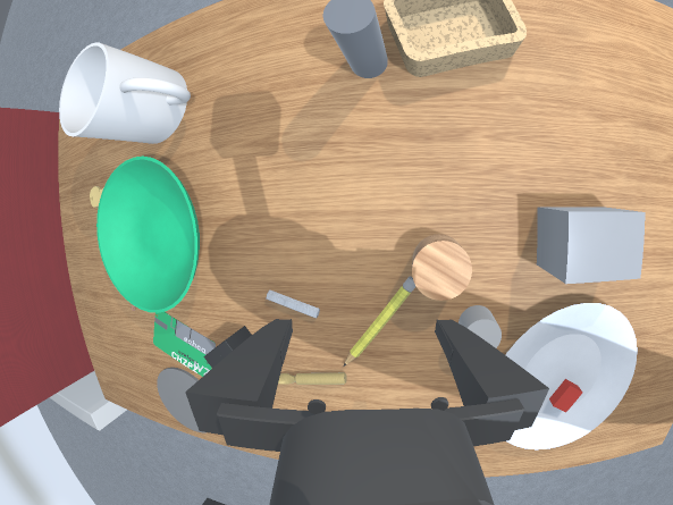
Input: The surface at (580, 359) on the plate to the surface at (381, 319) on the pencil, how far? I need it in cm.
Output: 18.6
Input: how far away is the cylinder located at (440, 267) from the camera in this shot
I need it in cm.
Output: 19.9
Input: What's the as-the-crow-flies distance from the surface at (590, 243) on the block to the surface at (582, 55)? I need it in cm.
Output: 16.3
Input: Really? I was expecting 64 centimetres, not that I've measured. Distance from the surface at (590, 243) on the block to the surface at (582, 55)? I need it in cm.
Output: 16.3
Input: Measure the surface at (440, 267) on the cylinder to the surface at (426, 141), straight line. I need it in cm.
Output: 9.3
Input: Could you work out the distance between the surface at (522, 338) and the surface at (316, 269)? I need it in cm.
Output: 17.3
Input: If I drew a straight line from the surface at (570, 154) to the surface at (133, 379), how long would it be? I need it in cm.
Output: 55
